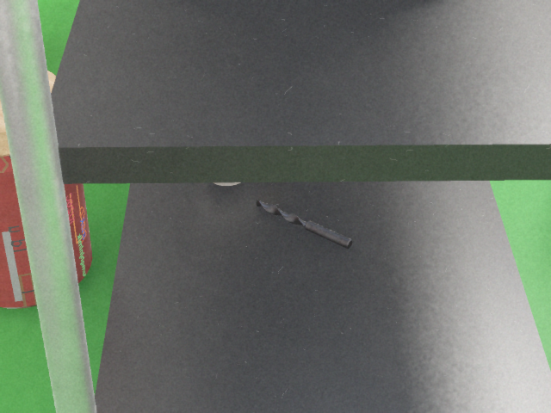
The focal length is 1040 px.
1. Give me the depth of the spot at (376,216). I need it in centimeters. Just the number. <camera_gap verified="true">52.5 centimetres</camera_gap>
52.5
